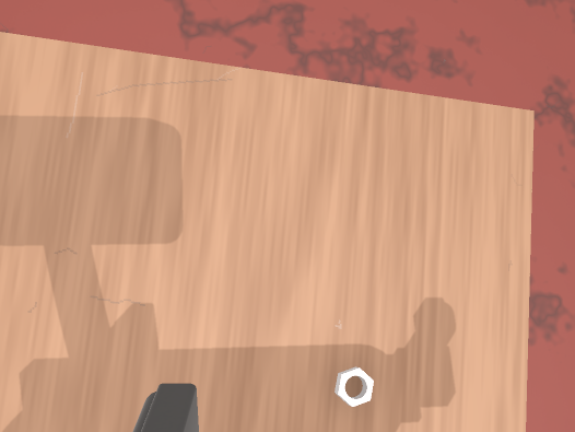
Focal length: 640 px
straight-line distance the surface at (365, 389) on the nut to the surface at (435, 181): 0.09 m
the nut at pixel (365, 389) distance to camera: 0.24 m
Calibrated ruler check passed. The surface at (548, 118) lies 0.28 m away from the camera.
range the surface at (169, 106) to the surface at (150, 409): 0.16 m
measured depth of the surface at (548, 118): 0.28 m
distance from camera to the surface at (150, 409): 0.13 m
